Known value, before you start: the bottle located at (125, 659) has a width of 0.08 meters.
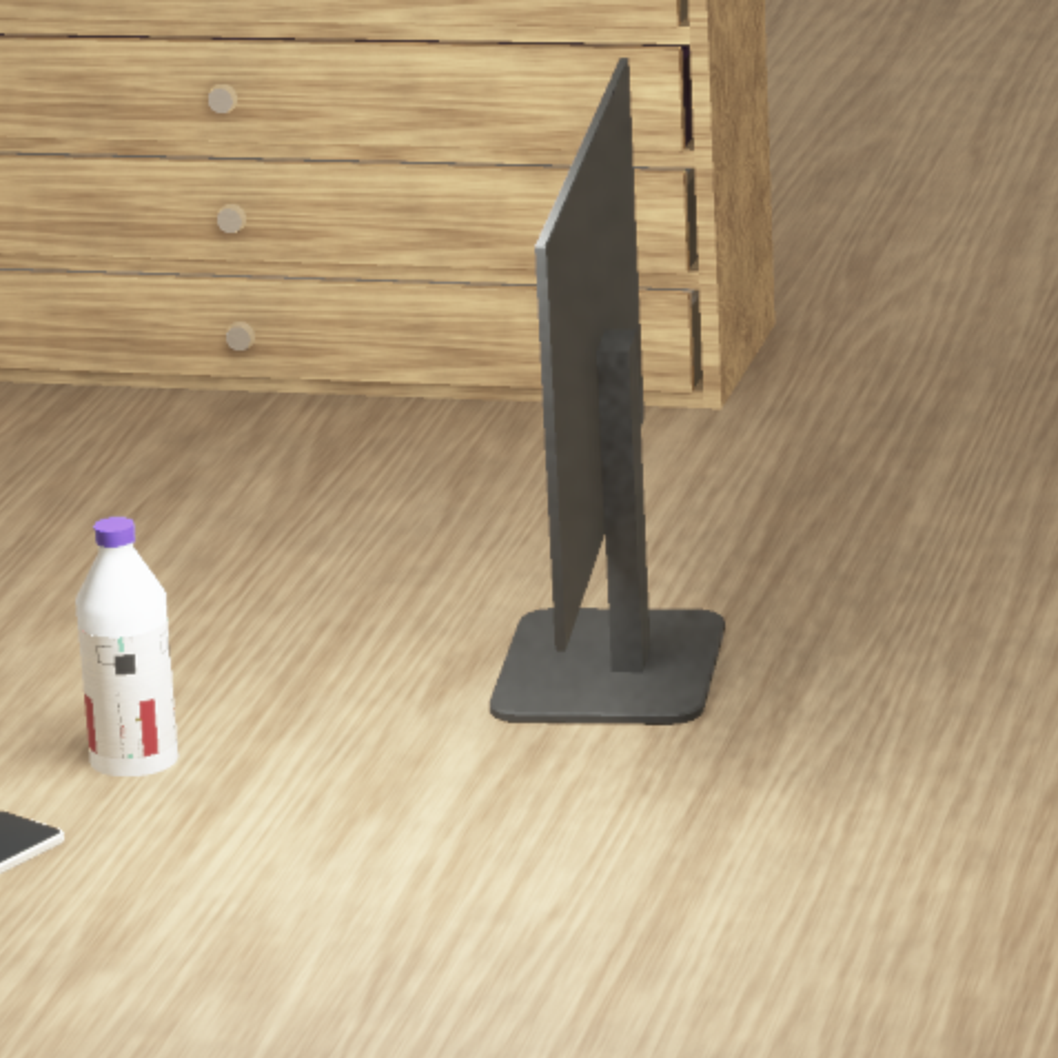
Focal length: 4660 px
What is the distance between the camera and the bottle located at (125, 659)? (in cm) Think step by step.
True size ≈ 8.0 cm (given)
Opposite edges: (80, 650), (168, 643)
Size in pixels = sqrt((168 - 80)^2 + (650 - 643)^2) = 88 px
Depth = focal length * true size / size in pixels = 4660 * 8.0 / 88 = 423.6 cm
